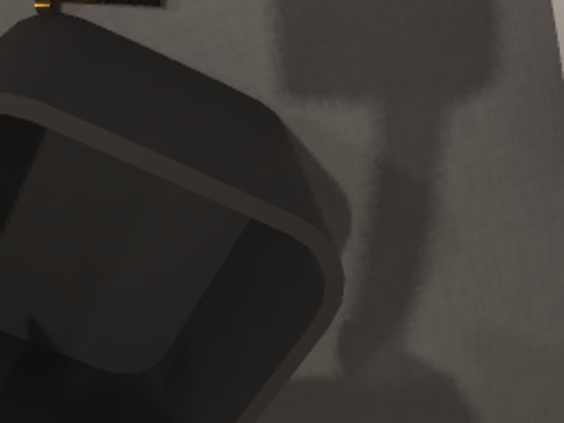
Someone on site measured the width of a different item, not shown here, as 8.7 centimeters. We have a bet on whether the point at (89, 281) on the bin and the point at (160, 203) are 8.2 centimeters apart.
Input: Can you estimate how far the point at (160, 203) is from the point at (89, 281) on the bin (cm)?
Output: 3.5 centimeters
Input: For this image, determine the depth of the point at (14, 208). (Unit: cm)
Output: 19.3 centimeters
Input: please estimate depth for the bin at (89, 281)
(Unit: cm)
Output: 20.8 centimeters
